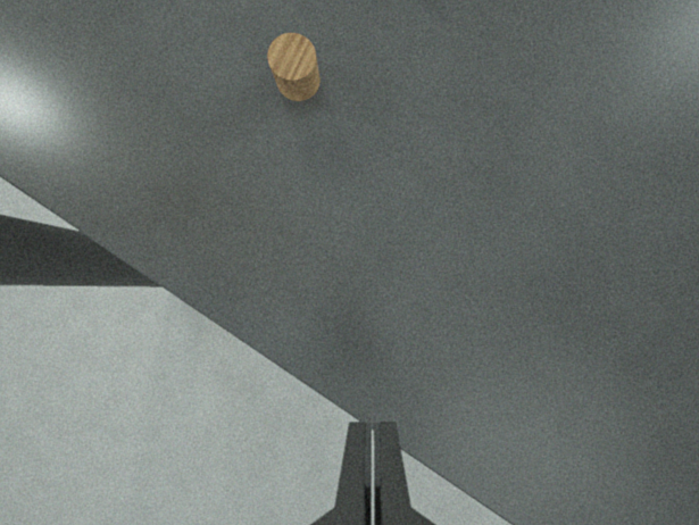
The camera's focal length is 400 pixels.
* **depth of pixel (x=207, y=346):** 110.5 centimetres.
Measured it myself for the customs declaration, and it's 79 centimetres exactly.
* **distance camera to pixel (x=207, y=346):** 79 centimetres.
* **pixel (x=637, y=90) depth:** 24.7 centimetres.
